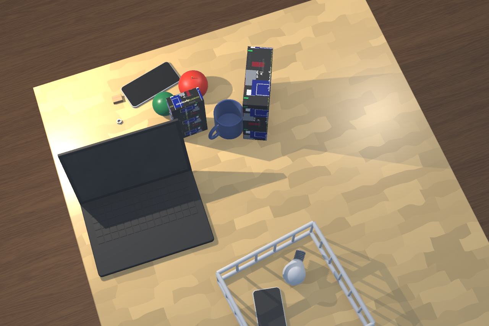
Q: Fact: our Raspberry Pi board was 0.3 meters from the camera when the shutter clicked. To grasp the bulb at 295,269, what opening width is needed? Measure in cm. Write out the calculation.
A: Distance from the camera: about 174.6 cm
Opposite edges: (284, 267), (304, 267)
Size in the image = 304 - 284 = 20 px
Focal length: about 710 px
Physical size = distance from the camera * size in the image / focal length = 174.6 * 20 / 710 = 4.9 cm
